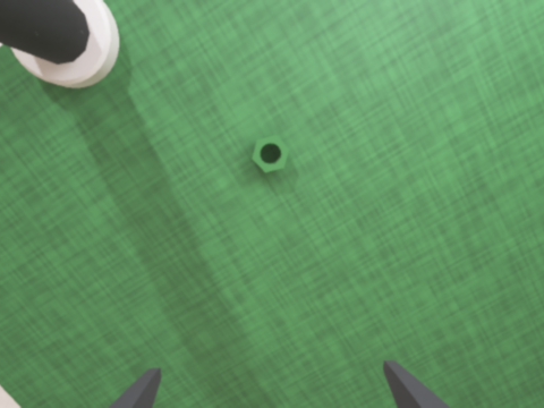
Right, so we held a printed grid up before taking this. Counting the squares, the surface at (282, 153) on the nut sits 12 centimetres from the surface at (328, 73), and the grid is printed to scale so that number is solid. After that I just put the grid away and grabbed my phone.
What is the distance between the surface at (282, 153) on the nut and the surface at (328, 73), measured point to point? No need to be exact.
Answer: 12 centimetres.
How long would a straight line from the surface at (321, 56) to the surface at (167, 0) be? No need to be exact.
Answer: 20 centimetres.
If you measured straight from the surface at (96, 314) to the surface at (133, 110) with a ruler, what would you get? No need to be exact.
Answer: 30 centimetres.
